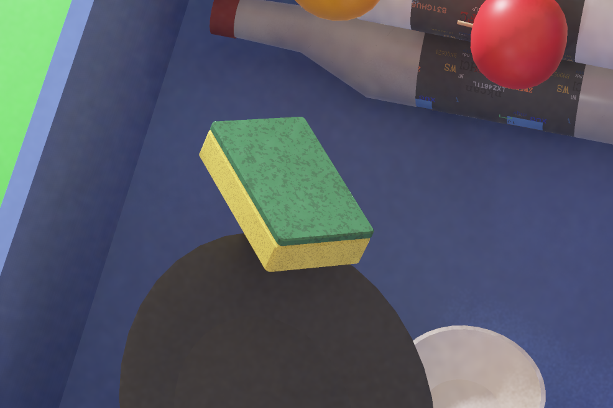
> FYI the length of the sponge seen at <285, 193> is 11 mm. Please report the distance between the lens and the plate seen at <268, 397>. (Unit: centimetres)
147 cm
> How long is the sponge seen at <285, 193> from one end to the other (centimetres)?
It looks closer to 11 cm, so I'd double-check that 11 mm.
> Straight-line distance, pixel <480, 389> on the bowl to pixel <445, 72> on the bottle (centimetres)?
22 cm
